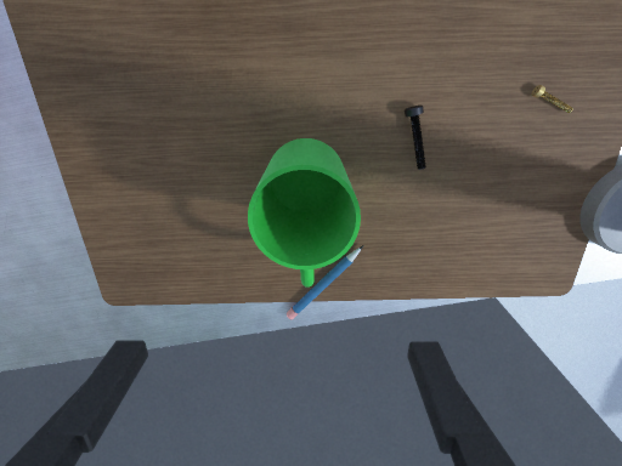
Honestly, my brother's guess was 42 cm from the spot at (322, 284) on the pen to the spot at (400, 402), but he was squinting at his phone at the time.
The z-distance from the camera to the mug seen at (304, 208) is 31.7 cm.
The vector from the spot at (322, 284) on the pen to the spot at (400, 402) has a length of 46.1 cm.
